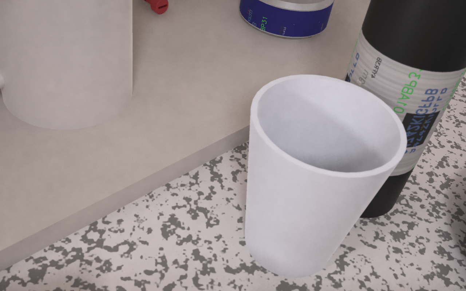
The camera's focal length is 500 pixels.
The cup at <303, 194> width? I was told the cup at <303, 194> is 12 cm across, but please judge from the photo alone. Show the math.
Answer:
Depth ≈ 24.1 cm
Endpoints: (249, 131), (362, 212)
Apparent size = √((362 − 249)² + (212 − 131)²) = 139 px
Actual size = depth × apparent size / focal length = 24.1 × 139 / 500 = 6.7 cm
